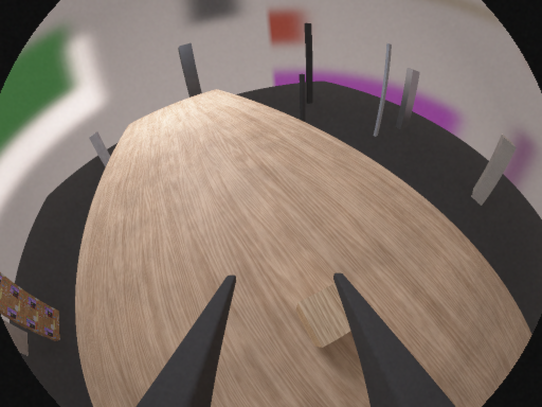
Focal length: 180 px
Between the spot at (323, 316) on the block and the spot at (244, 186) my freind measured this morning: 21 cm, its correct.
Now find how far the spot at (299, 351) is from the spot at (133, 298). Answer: 19.4 cm
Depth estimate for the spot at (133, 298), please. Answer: 15.5 cm
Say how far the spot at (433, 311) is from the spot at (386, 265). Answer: 8.4 cm
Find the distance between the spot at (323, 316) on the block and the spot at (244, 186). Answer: 21 cm
